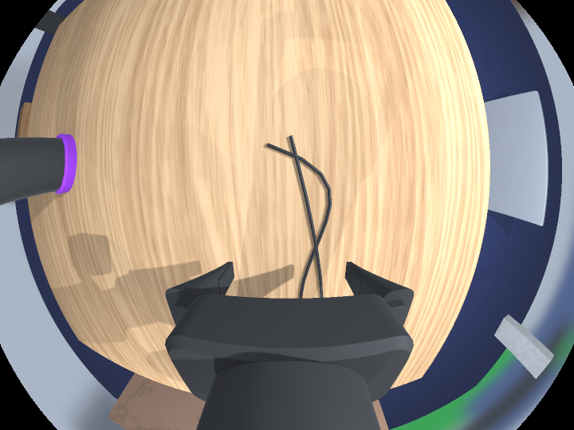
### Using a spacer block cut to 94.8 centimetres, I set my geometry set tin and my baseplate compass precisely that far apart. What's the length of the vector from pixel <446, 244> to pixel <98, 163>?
Approx. 42.3 centimetres.

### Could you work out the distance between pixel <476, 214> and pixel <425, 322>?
Approx. 16.1 centimetres.

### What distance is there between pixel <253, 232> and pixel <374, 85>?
Approx. 17.5 centimetres.

